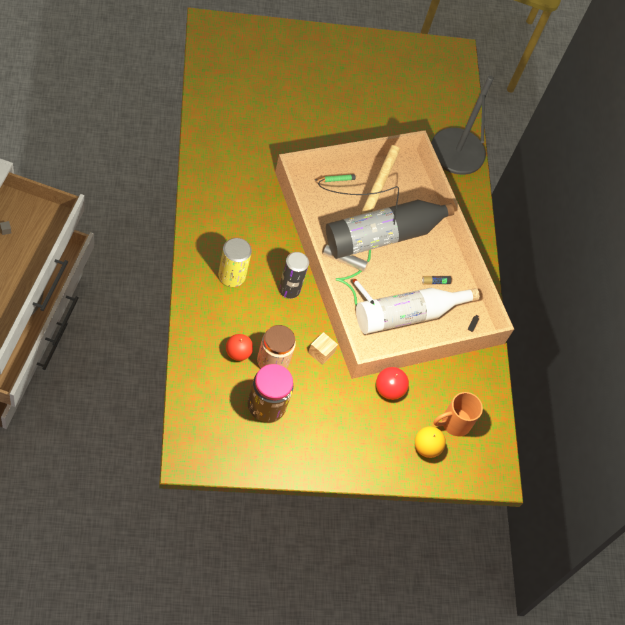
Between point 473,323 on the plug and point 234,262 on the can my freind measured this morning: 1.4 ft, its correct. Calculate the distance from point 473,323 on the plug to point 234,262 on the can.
1.4 ft
